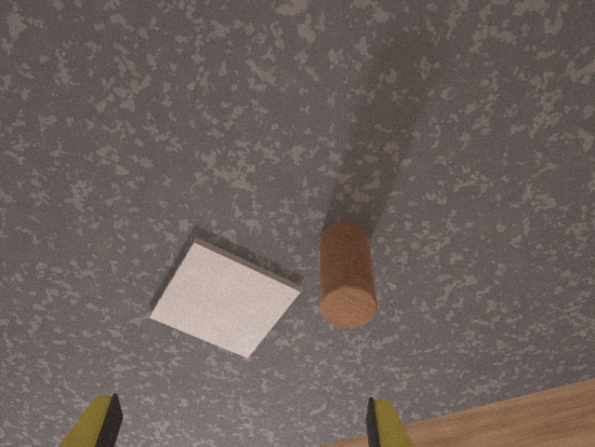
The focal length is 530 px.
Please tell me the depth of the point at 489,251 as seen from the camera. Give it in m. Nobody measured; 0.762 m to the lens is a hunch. 0.383
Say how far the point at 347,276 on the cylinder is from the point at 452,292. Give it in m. 0.124
